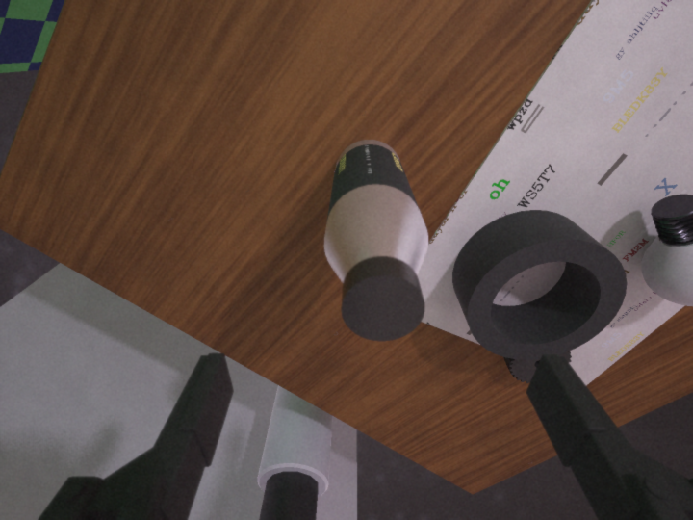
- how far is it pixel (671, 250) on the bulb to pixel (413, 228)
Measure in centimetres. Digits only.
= 21.9
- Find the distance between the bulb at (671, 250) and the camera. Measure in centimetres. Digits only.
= 24.7
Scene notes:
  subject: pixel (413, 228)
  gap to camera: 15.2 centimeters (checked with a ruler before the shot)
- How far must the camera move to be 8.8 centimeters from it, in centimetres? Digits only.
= 6.4
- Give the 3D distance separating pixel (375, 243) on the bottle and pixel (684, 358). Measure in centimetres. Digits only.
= 40.3
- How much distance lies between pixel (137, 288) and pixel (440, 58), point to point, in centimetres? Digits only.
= 30.7
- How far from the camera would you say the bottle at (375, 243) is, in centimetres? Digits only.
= 13.9
